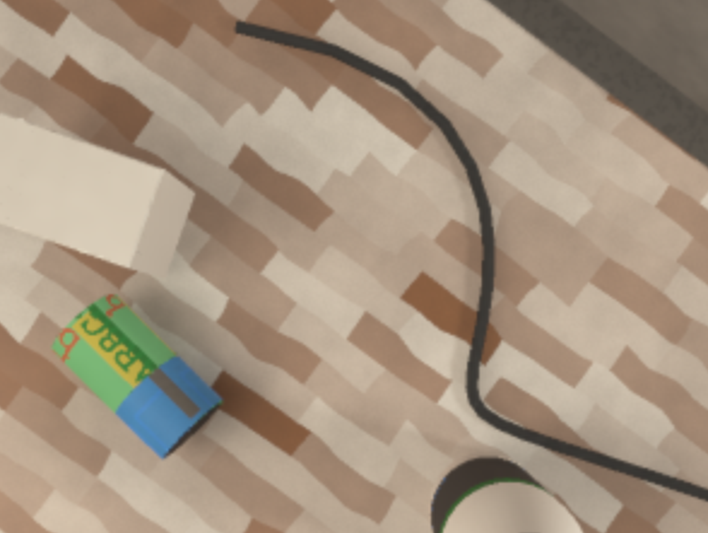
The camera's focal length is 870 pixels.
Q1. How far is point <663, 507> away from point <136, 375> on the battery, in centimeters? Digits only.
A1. 22.3

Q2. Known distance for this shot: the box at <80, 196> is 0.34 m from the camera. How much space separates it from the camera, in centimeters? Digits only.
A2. 34

